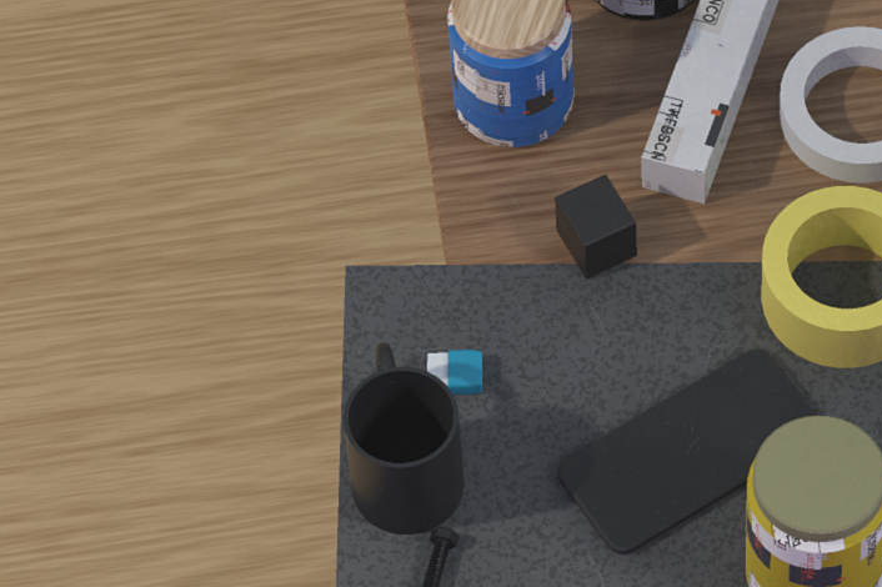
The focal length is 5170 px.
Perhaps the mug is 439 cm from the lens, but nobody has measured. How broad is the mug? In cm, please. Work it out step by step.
Depth ≈ 319.6 cm
Edge pixels: (346, 442), (458, 433)
Size in pixels = √((458 - 346)² + (442 - 433)²) = 112 px
Actual size = depth · size in pixels / focal length = 319.6 · 112 / 5170 = 6.9 cm
